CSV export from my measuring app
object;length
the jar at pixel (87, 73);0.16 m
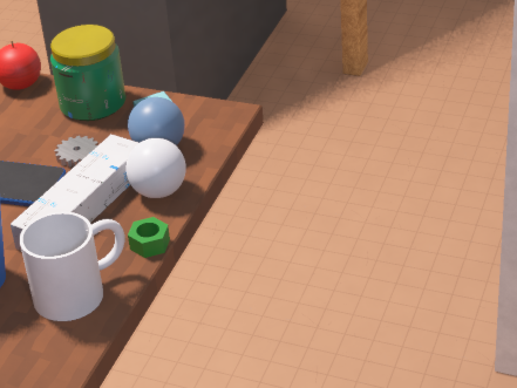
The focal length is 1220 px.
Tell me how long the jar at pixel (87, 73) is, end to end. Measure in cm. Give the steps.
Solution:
Real size ~ 16.0 cm (as stated)
There's nothing to calculate: the length is 16.0 cm.
